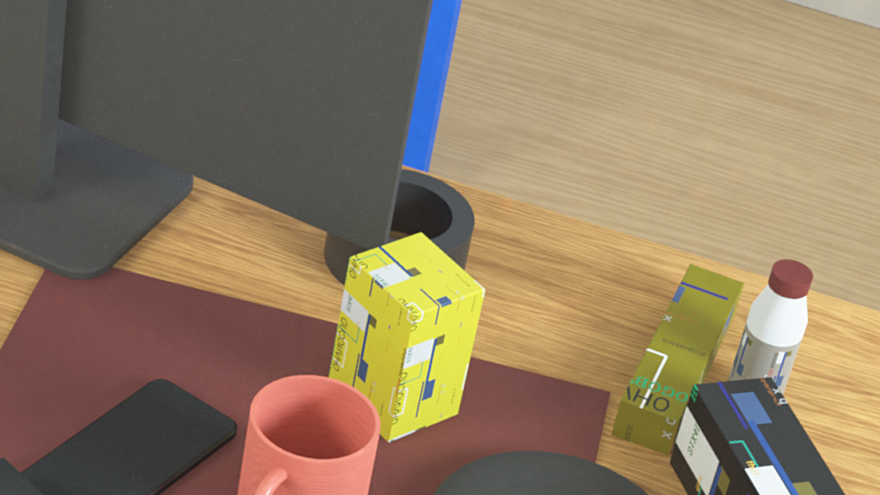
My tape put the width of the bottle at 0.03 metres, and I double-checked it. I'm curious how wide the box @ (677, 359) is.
The span of the box @ (677, 359) from edge to edge is 0.04 metres.
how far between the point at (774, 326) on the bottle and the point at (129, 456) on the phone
The distance from the point at (774, 326) on the bottle to the point at (129, 456) on the phone is 0.34 metres.
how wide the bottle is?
The physical width of the bottle comes out to 0.03 metres.
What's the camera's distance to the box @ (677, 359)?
In camera coordinates, the box @ (677, 359) has a depth of 1.28 metres.
